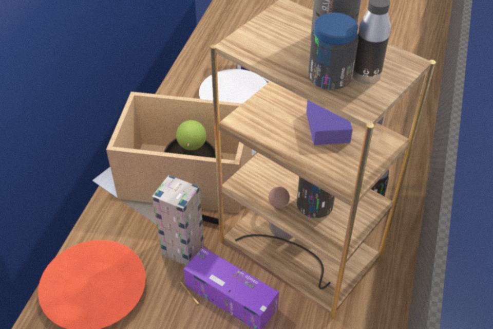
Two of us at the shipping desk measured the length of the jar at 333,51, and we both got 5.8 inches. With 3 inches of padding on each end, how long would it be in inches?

11.8 inches

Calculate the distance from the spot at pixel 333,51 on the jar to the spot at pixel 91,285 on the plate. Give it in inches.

39.2 inches

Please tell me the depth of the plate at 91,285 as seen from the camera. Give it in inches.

69.3 inches

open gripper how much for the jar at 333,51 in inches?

3.4 inches

